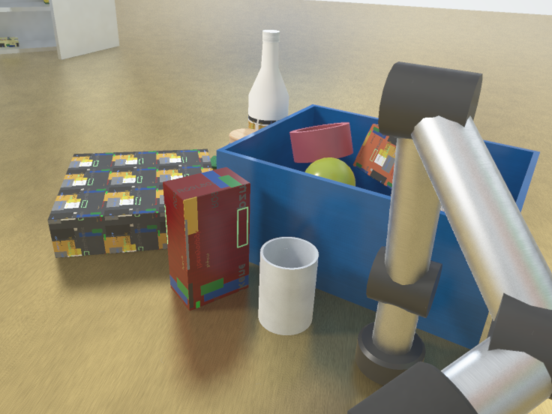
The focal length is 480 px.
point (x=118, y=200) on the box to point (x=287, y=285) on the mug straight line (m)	0.34
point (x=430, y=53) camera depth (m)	2.418
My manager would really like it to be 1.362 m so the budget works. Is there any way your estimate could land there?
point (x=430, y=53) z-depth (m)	2.418
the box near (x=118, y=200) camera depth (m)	0.758
